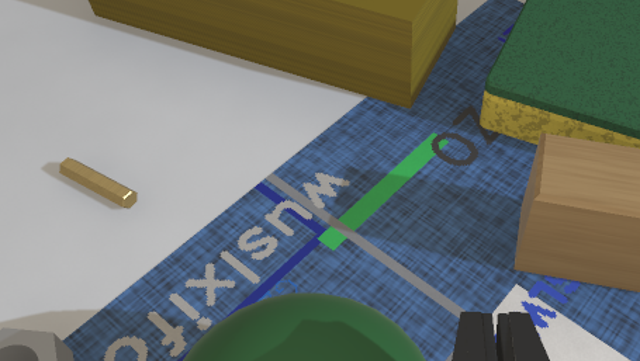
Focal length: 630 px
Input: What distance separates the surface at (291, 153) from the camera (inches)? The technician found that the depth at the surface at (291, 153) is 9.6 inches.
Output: 9.6 inches
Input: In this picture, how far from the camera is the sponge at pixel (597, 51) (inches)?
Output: approx. 9 inches
